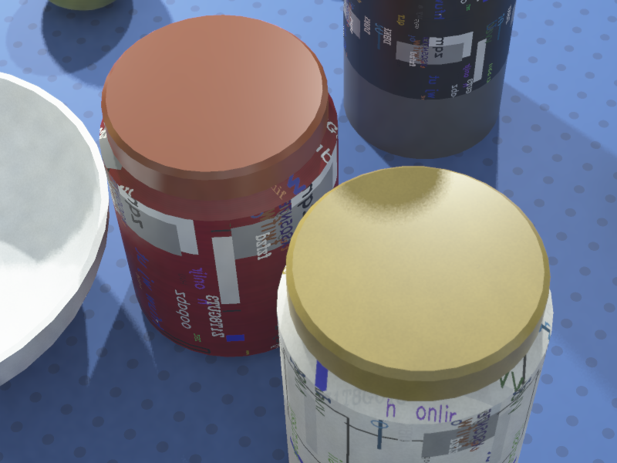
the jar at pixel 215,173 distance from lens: 0.4 metres
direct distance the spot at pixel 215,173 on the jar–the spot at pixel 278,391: 0.12 metres
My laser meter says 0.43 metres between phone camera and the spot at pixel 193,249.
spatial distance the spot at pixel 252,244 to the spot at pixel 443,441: 0.12 metres
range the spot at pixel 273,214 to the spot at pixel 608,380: 0.16 metres
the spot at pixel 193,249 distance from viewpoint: 0.43 metres
